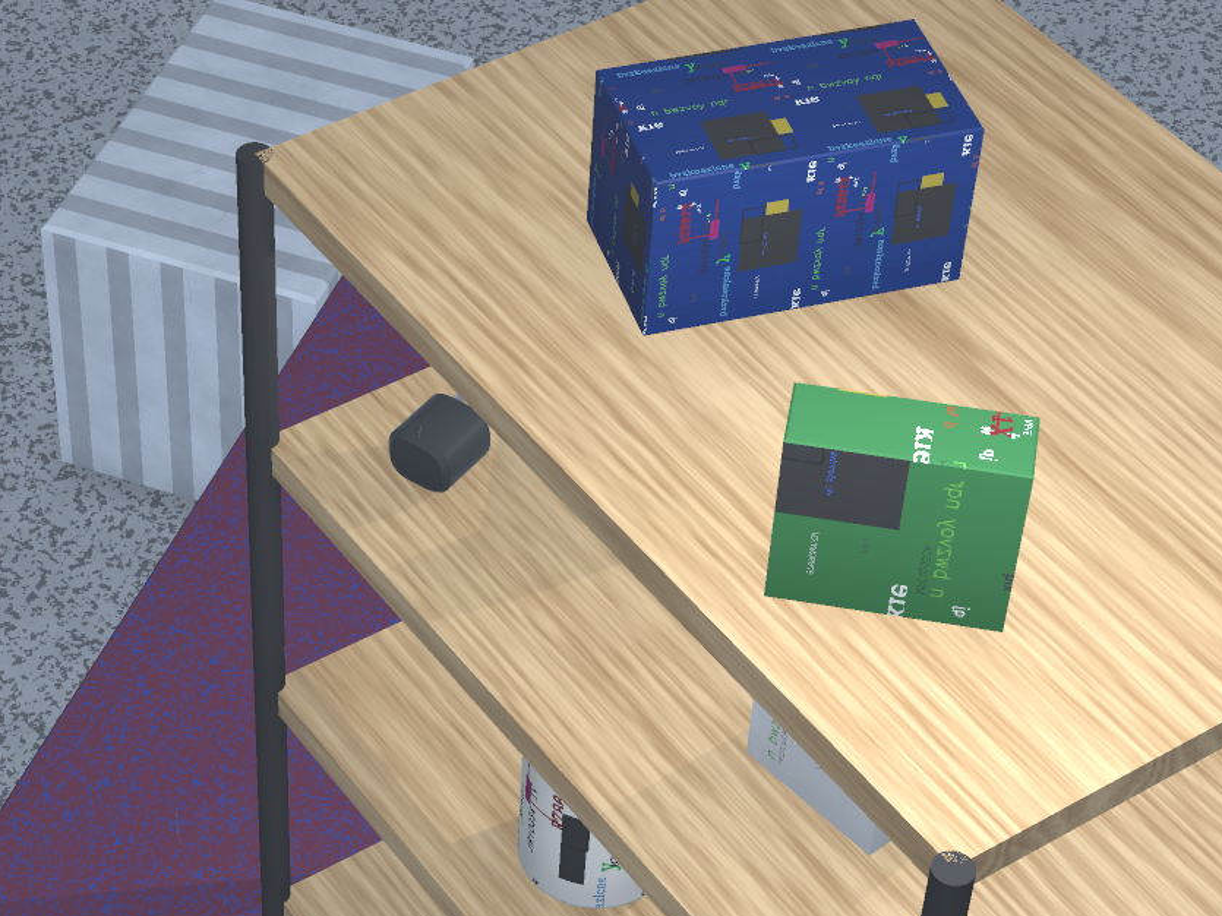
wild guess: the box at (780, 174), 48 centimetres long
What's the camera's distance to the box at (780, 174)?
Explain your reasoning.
Actual size ≈ 14.8 cm
Edge pixels: (586, 208), (981, 144)
Size in the image = √((981 - 586)² + (208 - 144)²) = 400 px
Focal length ≈ 3310 px
Distance from the camera = focal length × actual size / size in the image = 3310 × 14.8 / 400 = 122.5 cm
